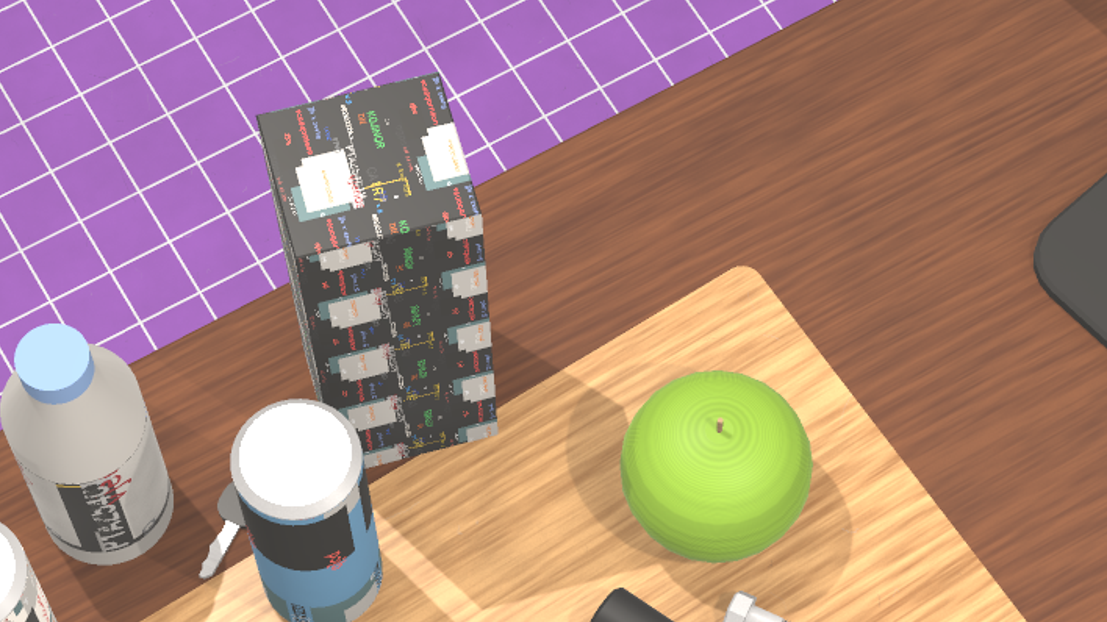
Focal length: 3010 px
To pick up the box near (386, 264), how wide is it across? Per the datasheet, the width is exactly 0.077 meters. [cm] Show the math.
True size: about 7.7 cm (as stated)
So the width is 7.7 cm.
